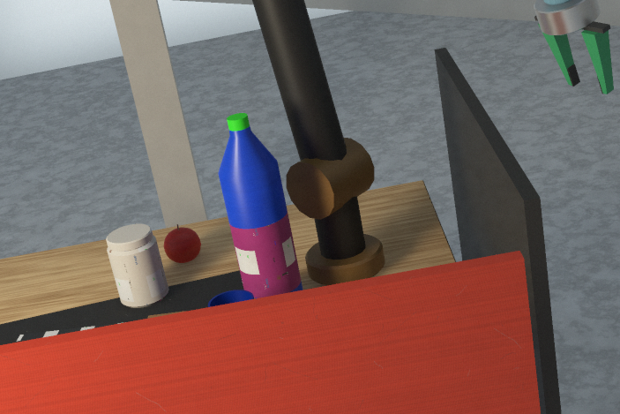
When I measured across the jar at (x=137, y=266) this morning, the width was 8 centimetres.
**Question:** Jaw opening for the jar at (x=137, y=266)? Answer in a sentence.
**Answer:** The span of the jar at (x=137, y=266) from edge to edge is 8 centimetres.

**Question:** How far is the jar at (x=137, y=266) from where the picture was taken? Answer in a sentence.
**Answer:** In camera coordinates, the jar at (x=137, y=266) has a depth of 189 centimetres.

